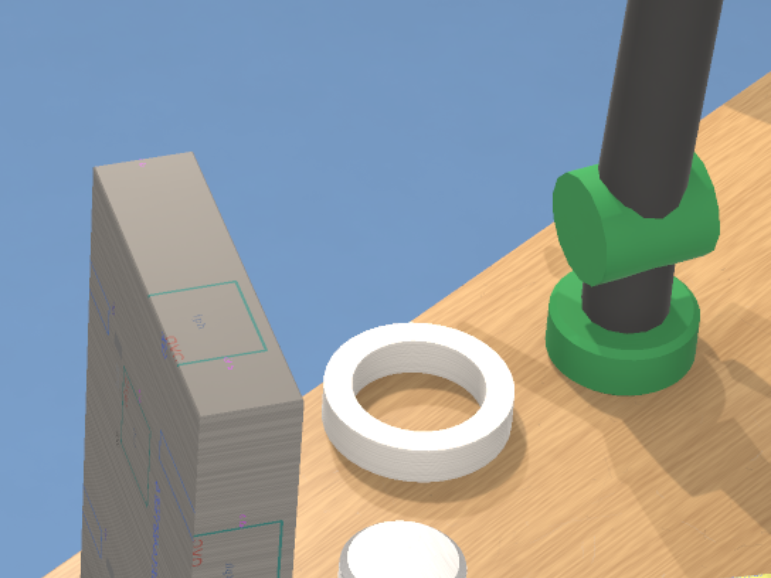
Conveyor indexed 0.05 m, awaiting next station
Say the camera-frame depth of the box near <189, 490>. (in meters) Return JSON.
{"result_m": 2.66}

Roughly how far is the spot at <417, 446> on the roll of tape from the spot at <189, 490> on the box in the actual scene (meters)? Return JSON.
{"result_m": 0.37}

